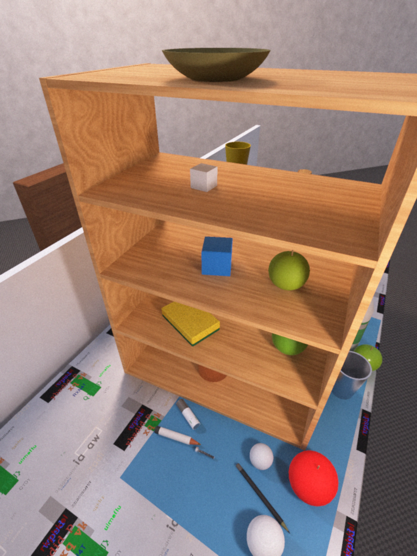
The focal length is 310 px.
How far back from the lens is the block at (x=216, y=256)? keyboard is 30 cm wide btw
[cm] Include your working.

True size ≈ 5.0 cm
Edge pixels: (201, 255), (231, 257)
Apparent size = sqrt((231 - 201)^2 + (257 - 255)^2) = 30 px
Distance from the camera = focal length * true size / apparent size = 310 * 5.0 / 30 = 51.7 cm
